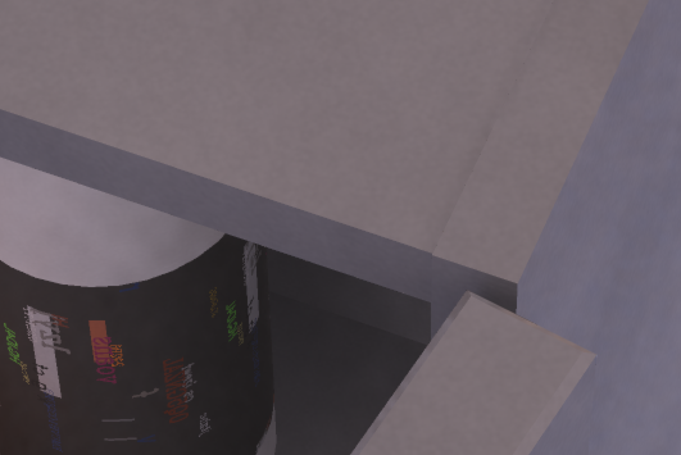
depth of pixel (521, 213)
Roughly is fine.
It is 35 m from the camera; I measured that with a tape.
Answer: It looks closer to 35 centimetres, so I'd double-check that 35 m.
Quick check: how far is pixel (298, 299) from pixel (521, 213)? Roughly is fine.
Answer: About 34 centimetres
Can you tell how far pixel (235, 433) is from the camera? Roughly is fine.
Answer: About 64 centimetres
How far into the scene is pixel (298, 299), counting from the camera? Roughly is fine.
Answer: About 69 centimetres
